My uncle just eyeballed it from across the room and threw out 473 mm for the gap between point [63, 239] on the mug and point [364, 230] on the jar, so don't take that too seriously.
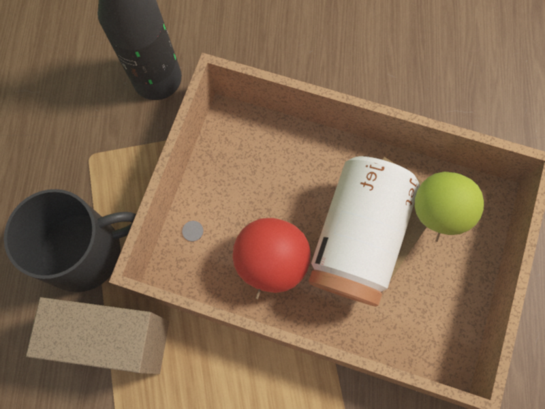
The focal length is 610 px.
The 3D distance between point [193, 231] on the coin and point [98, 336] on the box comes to 164 mm.
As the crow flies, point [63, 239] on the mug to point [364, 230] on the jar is 333 mm.
